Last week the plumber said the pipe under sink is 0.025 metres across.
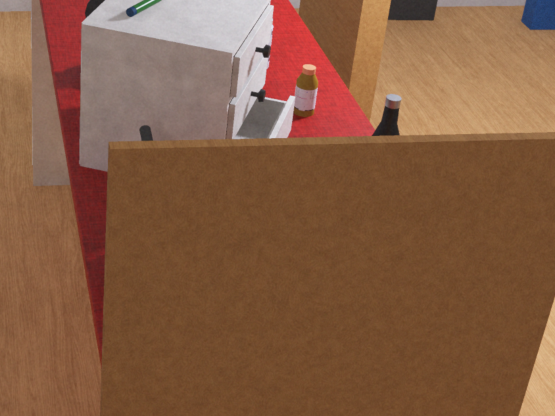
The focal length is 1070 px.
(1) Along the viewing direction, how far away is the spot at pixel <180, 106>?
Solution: It's 2.06 metres away.
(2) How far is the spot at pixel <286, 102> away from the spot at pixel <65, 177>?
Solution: Estimated: 1.41 metres.
